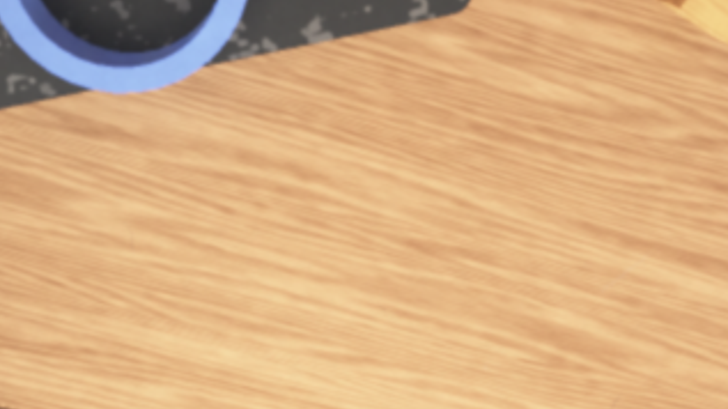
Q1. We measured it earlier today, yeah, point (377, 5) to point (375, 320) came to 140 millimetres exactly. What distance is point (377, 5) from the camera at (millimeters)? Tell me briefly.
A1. The depth of point (377, 5) is 378 millimetres.

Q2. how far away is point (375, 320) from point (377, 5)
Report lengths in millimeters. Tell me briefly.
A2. In the real scene, point (377, 5) and point (375, 320) are separated by 140 millimetres, point to point.

